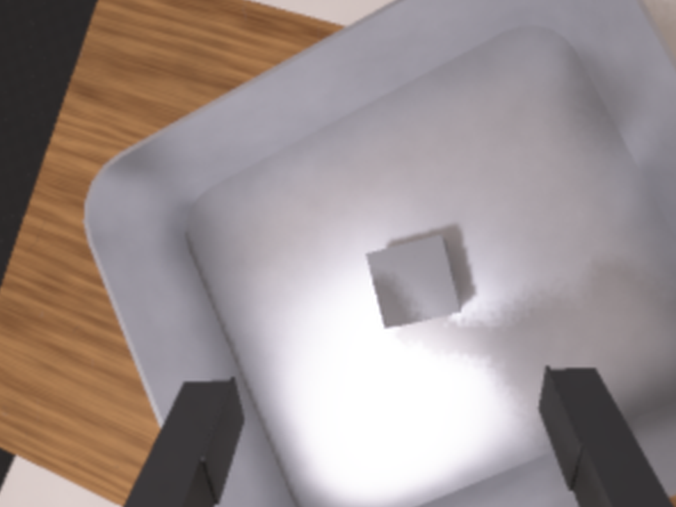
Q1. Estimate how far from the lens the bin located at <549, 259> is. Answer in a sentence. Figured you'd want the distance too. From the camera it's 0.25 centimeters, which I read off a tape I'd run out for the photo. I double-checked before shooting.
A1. About 26.7 centimeters, going by the photo. Is 0.25 centimeters a typo?

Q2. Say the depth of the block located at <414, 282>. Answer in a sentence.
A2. I'd estimate 24.7 centimeters.

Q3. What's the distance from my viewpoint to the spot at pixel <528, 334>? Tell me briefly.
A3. 26.8 centimeters, roughly.

